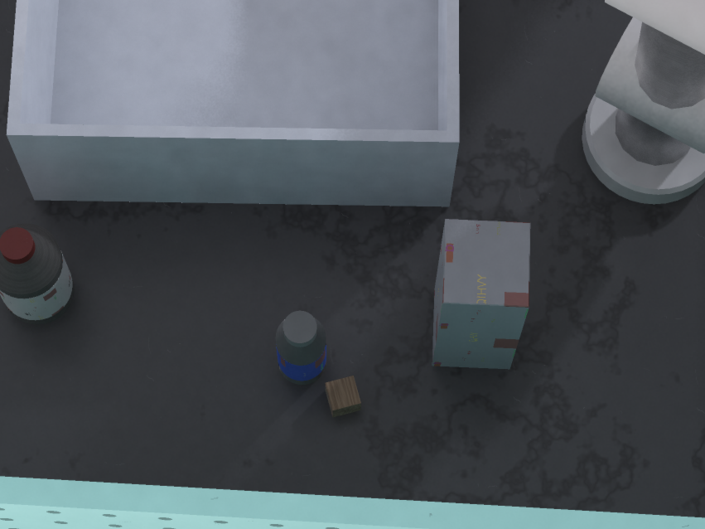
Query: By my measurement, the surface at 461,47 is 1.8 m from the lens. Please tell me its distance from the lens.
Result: The distance between the lens and the surface at 461,47 is 1.8 m.
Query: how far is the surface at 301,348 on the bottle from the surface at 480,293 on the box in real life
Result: The distance from the surface at 480,293 on the box to the surface at 301,348 on the bottle is 0.17 m.
